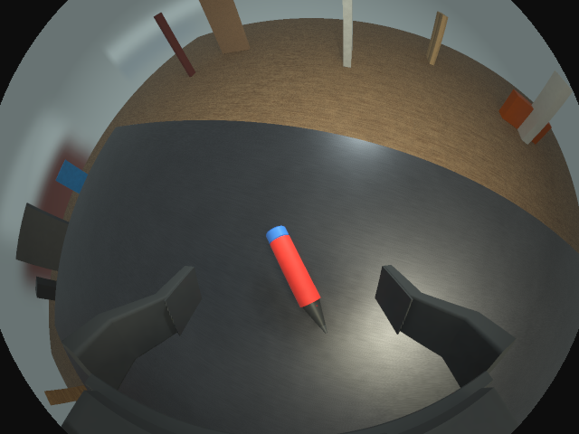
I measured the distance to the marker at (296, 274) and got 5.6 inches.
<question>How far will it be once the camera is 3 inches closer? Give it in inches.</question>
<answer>2.6 inches</answer>
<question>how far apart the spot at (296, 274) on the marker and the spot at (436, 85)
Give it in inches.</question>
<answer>99.4 inches</answer>
